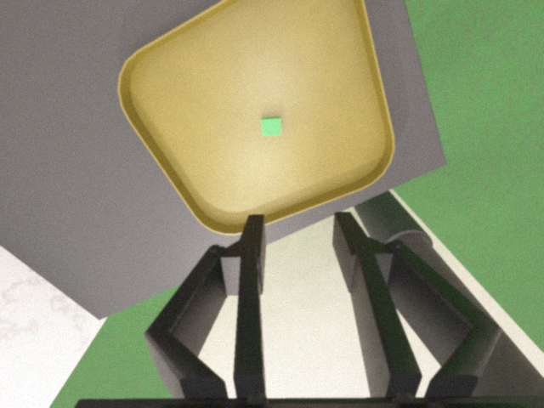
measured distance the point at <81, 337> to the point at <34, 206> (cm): 29
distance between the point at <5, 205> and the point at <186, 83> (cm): 39
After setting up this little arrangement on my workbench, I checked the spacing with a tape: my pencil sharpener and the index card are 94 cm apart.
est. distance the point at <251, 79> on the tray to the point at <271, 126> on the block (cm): 6.5
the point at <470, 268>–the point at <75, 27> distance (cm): 181.8
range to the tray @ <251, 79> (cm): 34.7
